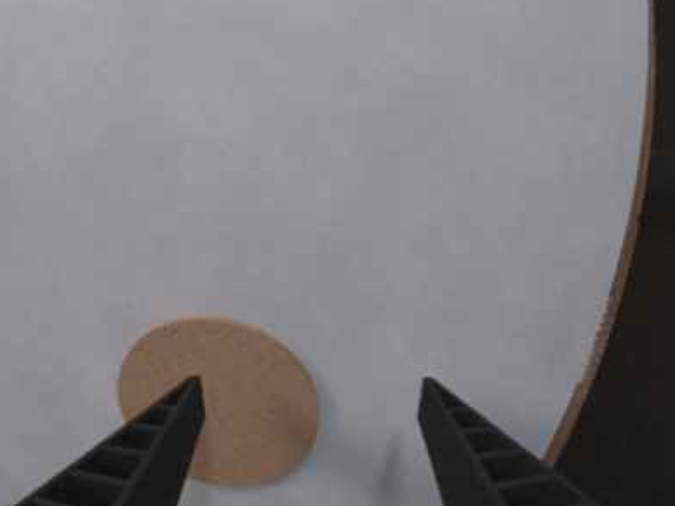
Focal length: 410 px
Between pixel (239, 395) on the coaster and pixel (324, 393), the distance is 0.035 m.
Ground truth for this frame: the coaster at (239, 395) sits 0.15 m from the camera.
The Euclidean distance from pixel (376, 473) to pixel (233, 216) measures 0.132 m.
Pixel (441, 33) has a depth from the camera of 0.126 m.
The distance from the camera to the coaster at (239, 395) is 0.15 m.
